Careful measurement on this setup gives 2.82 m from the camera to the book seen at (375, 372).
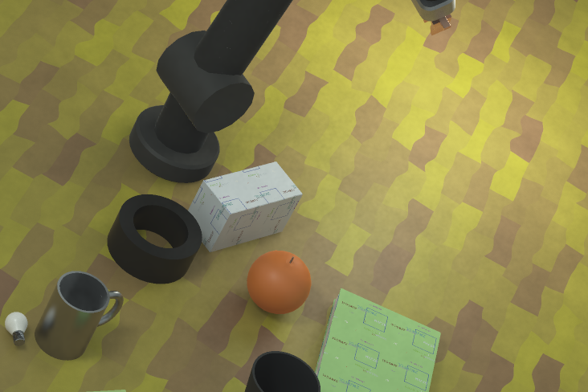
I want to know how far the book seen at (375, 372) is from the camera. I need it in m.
That's 2.82 m.
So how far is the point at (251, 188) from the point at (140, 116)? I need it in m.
It comes to 0.2 m.
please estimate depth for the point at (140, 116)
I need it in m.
That's 2.98 m.
